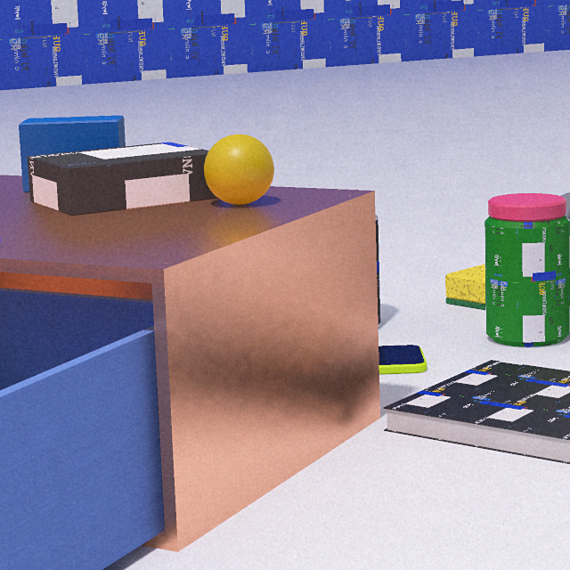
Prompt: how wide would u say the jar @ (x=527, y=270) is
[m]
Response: I'd put it at 0.074 meters.

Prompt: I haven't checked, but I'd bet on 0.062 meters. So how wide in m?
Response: Somewhere near 0.074 meters.

